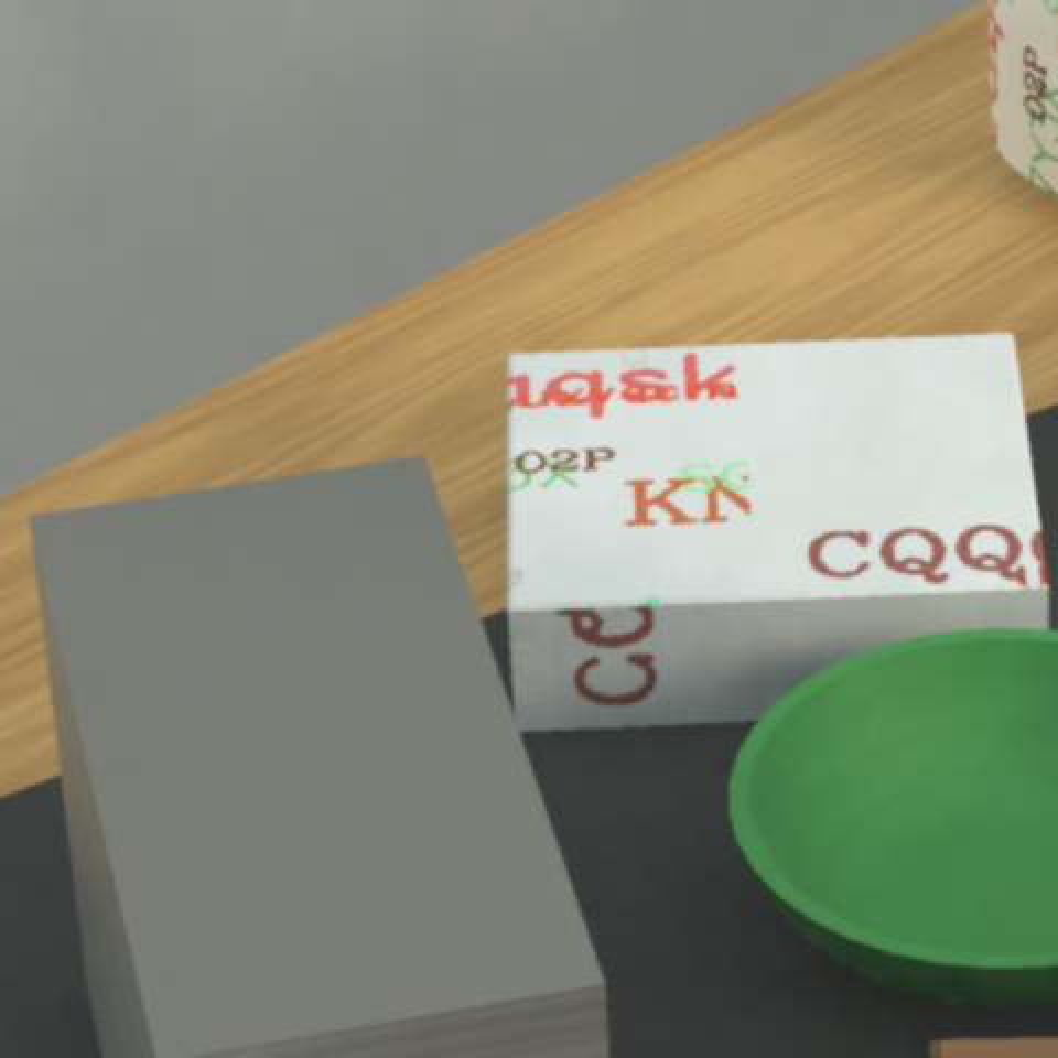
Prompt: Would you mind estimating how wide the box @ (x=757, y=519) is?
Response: 8.7 cm

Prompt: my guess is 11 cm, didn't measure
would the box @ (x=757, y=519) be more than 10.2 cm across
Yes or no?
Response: No

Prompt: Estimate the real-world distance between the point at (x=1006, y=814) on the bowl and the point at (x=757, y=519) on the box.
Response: 7 cm

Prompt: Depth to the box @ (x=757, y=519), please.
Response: 92.9 cm

